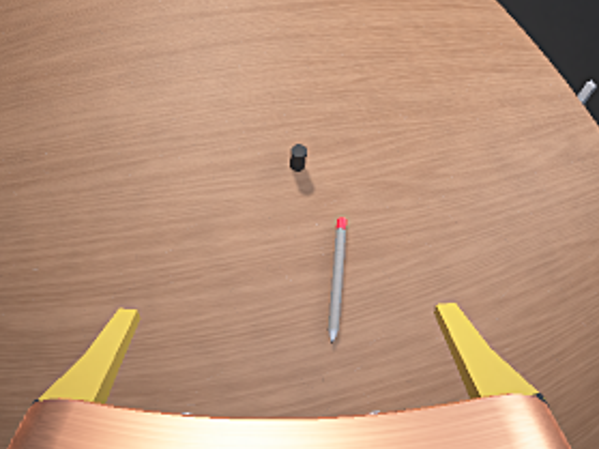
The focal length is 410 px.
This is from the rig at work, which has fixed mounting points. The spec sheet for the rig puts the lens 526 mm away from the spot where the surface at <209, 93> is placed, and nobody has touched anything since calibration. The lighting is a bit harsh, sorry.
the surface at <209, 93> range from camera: 526 mm.
